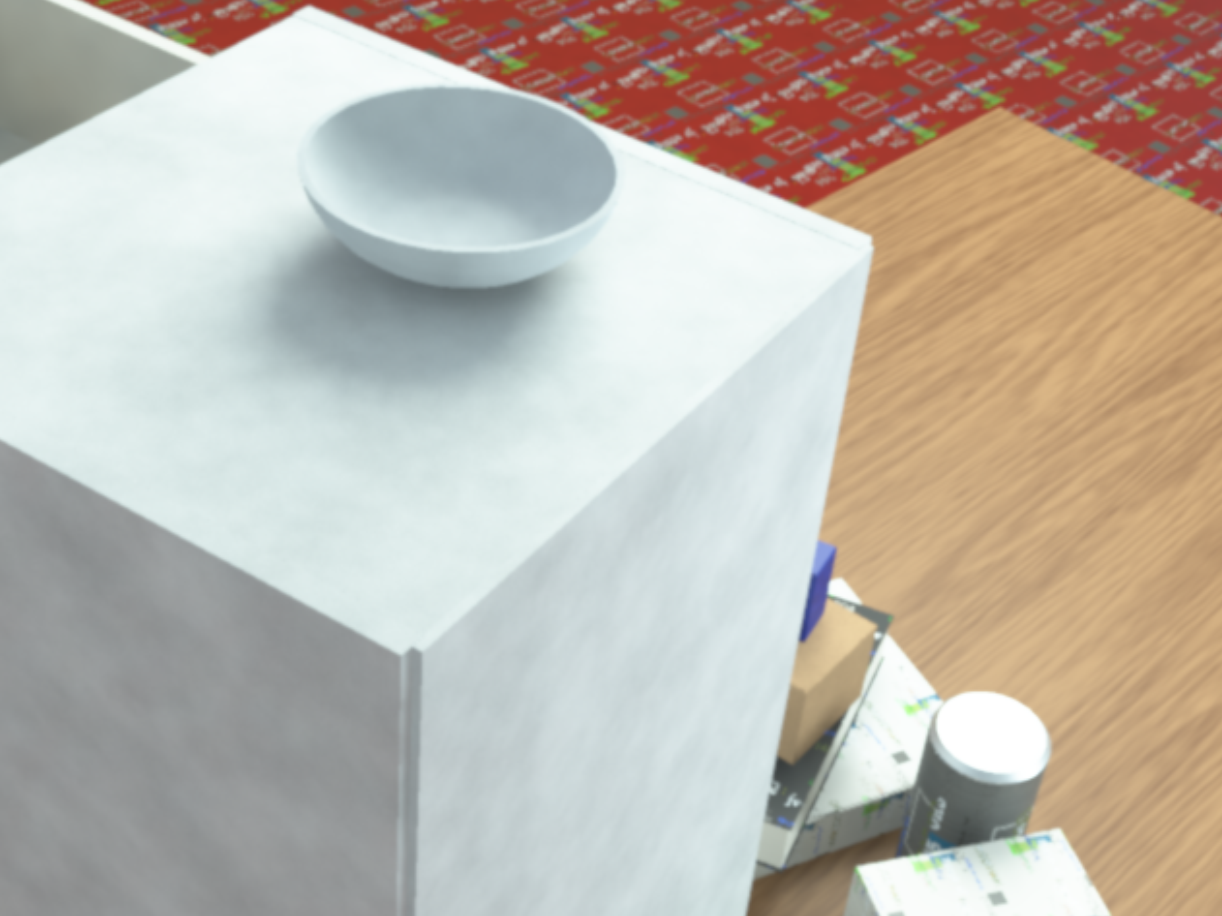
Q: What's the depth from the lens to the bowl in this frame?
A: about 764 mm
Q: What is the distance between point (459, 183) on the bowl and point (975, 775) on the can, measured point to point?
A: about 461 mm
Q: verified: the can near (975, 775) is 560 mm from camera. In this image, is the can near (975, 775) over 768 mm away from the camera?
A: nope
